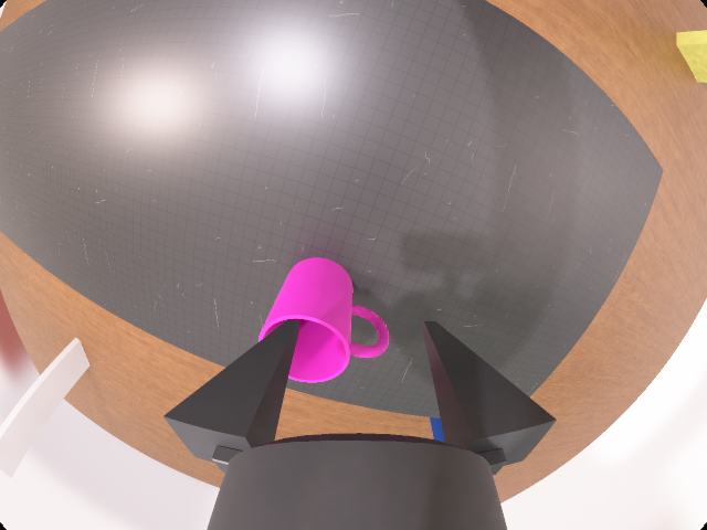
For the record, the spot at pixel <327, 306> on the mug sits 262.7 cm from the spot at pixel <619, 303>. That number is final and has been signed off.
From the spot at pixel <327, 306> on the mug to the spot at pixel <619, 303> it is 262.7 cm.
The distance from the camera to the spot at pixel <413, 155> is 27.7 cm.
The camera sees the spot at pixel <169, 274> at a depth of 34.8 cm.
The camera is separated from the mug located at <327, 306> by 24.8 cm.
